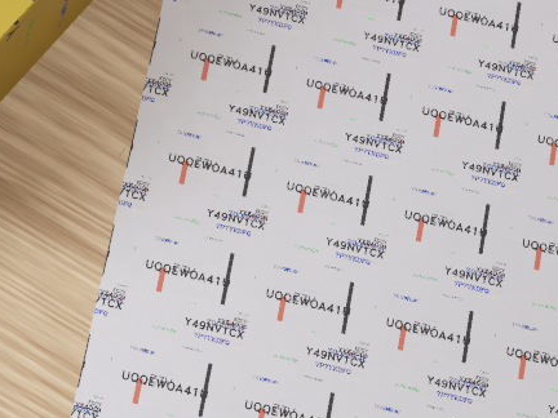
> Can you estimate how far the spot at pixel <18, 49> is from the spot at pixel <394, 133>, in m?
approx 0.17 meters
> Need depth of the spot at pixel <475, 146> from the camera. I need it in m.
That's 1.31 meters.
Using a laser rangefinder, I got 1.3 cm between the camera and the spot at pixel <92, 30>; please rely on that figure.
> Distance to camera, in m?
Roughly 1.3 meters. The 1.3 cm figure must have the wrong number or unit.
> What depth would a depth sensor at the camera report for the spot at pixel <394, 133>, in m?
1.31 meters.
